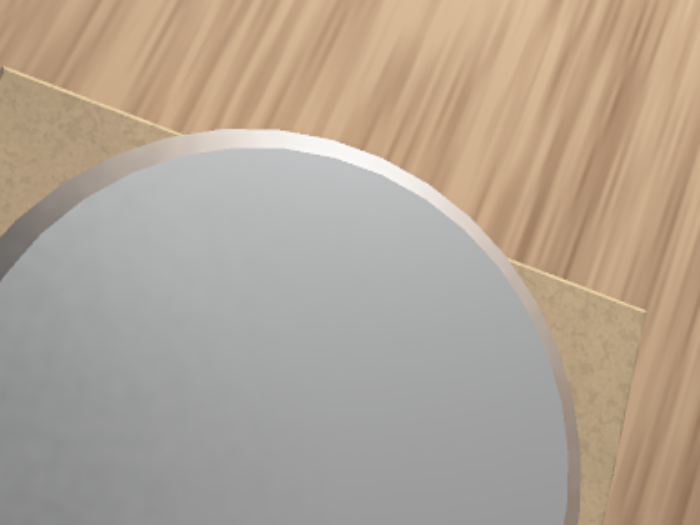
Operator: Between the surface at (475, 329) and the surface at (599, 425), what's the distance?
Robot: 52mm
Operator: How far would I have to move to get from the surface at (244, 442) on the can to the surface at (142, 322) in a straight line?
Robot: 19mm
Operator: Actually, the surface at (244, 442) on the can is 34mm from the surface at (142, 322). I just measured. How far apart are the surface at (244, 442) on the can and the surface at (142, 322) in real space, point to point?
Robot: 34mm
